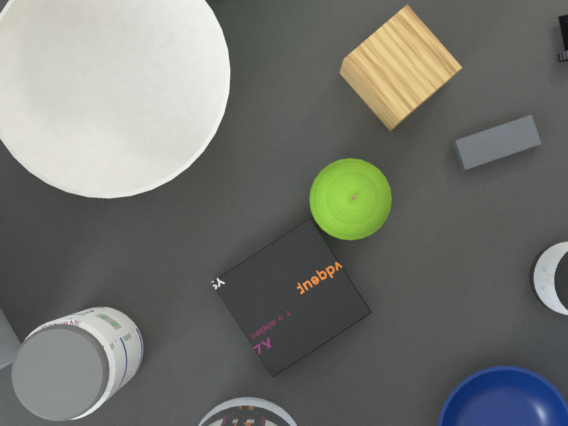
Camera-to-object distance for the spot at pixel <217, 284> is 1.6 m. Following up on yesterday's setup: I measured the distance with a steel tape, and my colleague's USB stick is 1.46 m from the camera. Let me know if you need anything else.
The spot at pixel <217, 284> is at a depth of 1.6 m.
